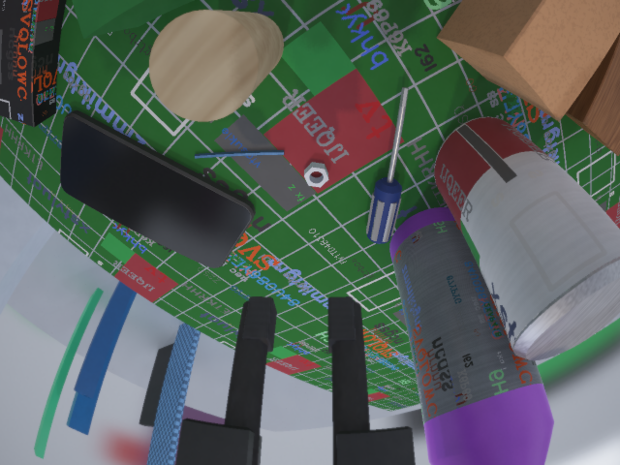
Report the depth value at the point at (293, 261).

The point at (293, 261) is at a depth of 22.6 centimeters.

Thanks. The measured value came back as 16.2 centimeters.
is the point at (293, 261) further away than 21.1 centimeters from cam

No.

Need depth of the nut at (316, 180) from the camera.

The nut at (316, 180) is at a depth of 12.4 centimeters.

